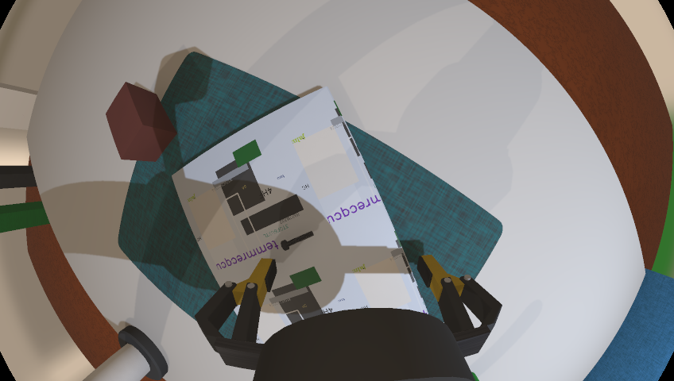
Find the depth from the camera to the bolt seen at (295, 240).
roughly 15.8cm

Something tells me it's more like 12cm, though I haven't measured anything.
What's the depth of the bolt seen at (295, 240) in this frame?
roughly 15.8cm

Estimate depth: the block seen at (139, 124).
roughly 13.1cm

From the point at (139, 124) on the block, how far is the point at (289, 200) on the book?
roughly 13.9cm

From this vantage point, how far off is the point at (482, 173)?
roughly 16.5cm

